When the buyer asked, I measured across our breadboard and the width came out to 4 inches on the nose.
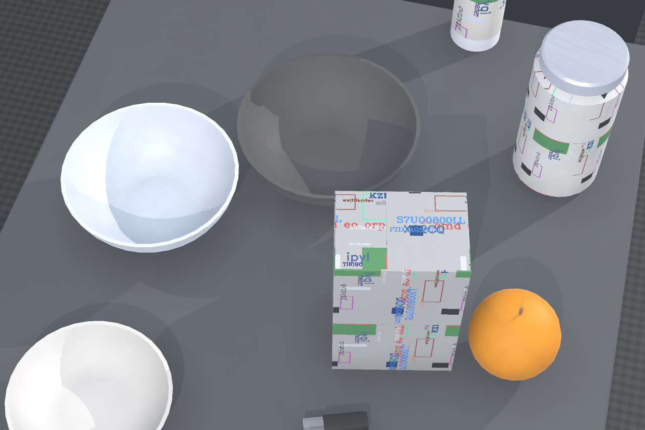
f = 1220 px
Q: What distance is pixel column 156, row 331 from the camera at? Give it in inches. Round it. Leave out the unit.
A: 37
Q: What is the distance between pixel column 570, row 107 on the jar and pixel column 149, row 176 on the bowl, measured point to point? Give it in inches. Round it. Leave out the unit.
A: 14
